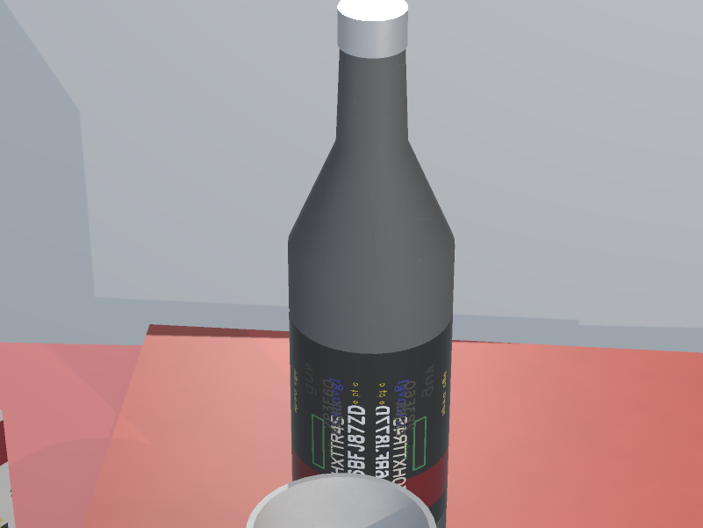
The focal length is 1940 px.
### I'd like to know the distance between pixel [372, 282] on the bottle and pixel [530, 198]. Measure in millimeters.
527 millimeters

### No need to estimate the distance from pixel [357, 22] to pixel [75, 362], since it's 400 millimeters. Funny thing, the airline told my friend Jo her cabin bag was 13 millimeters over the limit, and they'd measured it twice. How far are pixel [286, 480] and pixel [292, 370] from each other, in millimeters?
147 millimeters

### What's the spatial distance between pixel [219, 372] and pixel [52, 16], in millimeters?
322 millimeters

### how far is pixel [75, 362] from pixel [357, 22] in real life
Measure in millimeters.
400 millimeters

